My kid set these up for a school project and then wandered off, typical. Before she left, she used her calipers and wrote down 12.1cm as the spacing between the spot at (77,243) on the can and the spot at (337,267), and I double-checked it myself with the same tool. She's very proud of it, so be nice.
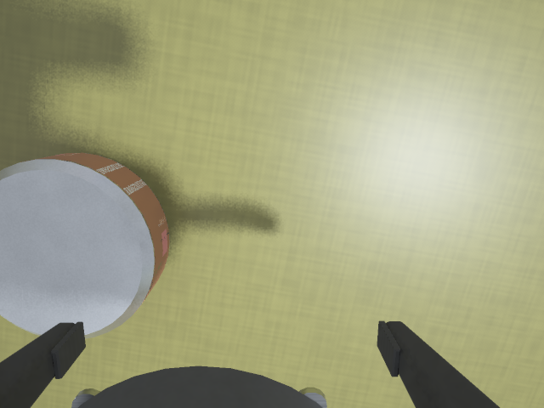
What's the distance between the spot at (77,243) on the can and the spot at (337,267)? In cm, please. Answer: Using the given value, 12.1cm.
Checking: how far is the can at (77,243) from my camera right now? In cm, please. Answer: That's 16.2cm.
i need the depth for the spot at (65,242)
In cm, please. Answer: It's 16.2cm away.
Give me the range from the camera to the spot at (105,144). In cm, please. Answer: The depth is 18.6cm.
